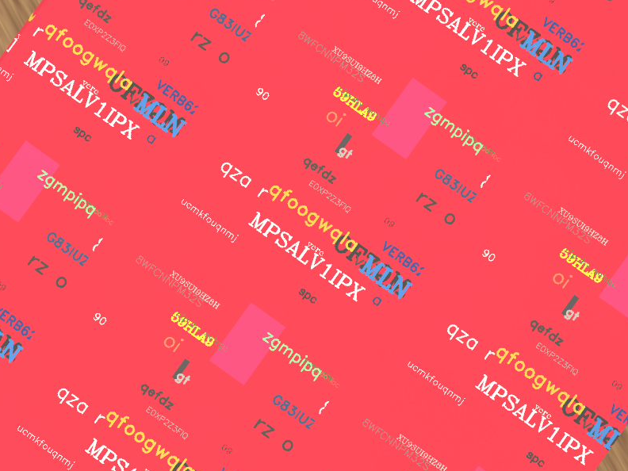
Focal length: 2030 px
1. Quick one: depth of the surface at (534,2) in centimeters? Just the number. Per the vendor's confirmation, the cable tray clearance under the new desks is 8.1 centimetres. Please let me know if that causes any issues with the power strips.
46.7
